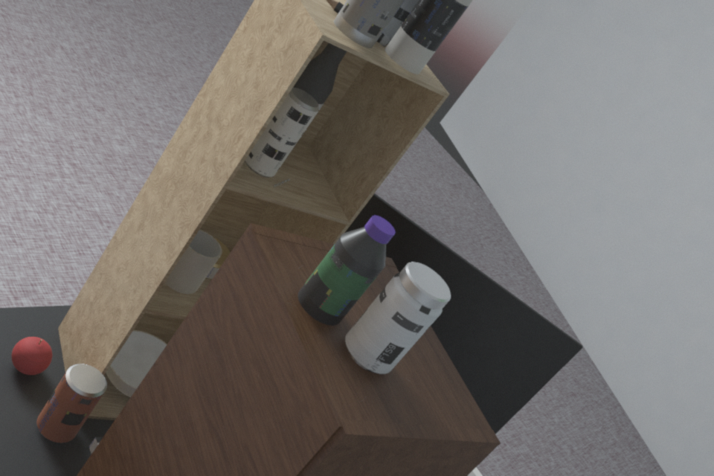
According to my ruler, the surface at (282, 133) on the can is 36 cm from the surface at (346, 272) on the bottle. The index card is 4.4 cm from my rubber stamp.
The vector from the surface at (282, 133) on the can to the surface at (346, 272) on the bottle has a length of 36 cm.
